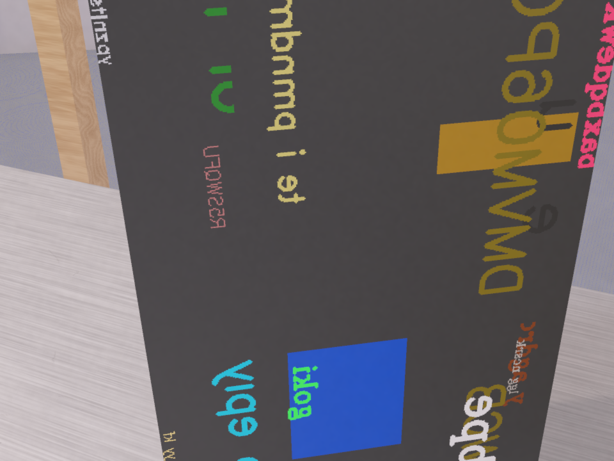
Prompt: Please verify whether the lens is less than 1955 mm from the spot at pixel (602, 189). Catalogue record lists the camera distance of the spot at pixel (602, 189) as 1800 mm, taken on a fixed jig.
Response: yes

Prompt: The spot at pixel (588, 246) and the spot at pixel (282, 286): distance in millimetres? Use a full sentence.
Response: As the crow flies, the spot at pixel (588, 246) to the spot at pixel (282, 286) is 1578 mm.

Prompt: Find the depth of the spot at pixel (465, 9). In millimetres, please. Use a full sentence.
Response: Measured from the camera, the spot at pixel (465, 9) is 106 mm away.

